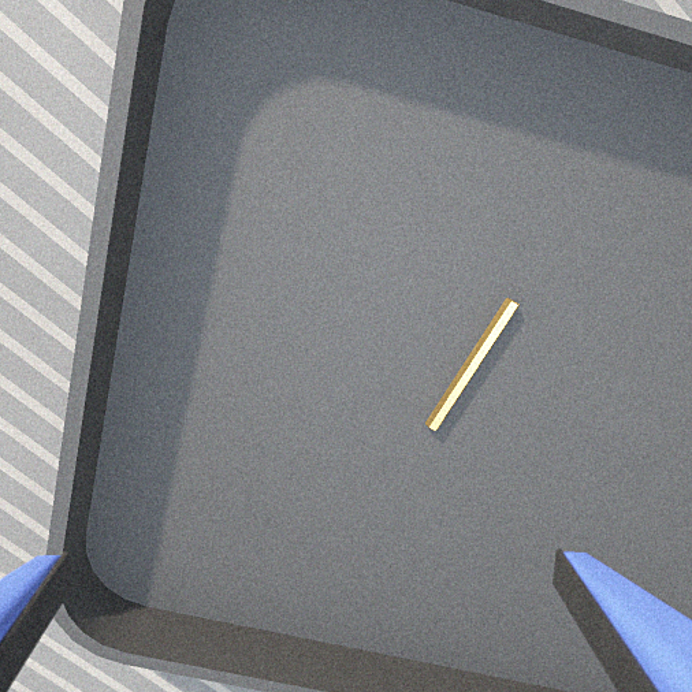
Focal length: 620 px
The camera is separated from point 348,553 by 7.5 inches.
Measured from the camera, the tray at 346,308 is 6.6 inches away.
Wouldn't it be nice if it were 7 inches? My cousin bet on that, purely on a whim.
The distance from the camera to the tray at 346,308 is 6.6 inches.
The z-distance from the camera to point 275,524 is 7.4 inches.
